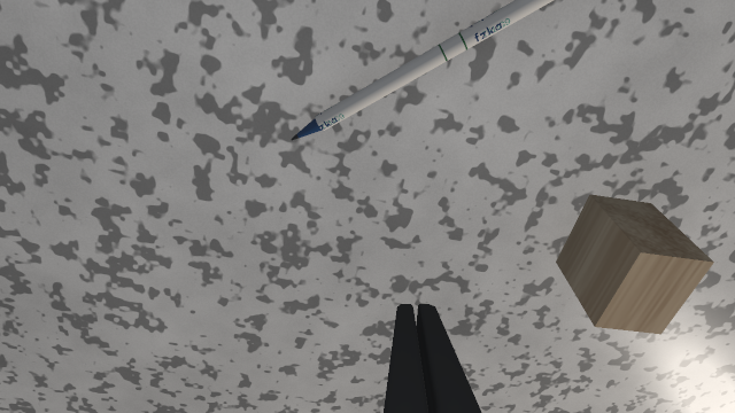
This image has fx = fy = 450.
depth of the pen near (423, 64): 7 in
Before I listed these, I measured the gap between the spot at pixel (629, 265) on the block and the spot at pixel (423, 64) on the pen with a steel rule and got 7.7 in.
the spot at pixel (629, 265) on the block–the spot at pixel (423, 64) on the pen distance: 7.7 in
